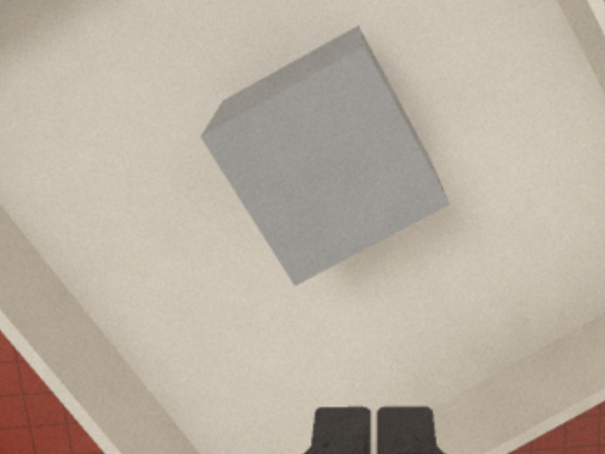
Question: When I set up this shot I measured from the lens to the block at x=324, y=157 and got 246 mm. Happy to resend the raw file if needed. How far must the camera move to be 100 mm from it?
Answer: 146 mm

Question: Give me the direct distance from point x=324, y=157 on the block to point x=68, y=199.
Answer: ~108 mm

